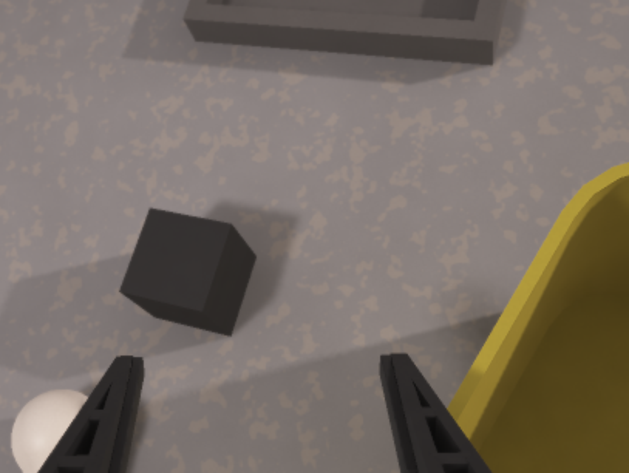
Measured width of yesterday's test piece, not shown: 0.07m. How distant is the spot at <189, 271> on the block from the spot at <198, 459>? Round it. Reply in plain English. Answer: It's about 0.06m.
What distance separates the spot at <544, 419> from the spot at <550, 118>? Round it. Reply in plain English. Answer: roughly 0.1m
